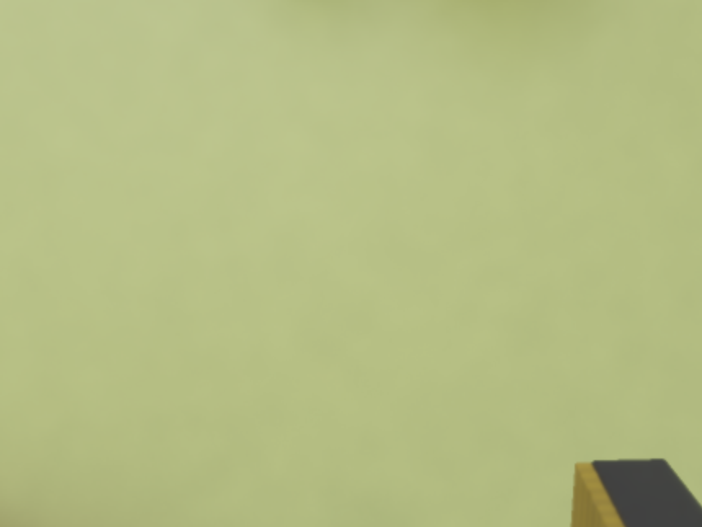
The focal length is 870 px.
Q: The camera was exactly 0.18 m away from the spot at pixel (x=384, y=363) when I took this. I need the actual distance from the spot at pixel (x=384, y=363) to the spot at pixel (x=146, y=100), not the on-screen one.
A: 0.096 m
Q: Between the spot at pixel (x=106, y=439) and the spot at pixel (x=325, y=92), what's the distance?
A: 0.097 m
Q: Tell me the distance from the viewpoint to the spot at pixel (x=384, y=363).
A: 0.18 m
